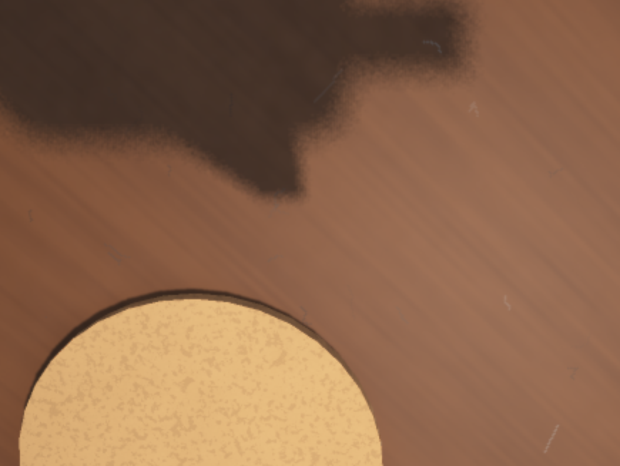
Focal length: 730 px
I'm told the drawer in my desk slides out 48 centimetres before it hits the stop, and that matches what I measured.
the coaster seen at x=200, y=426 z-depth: 21.1 centimetres.
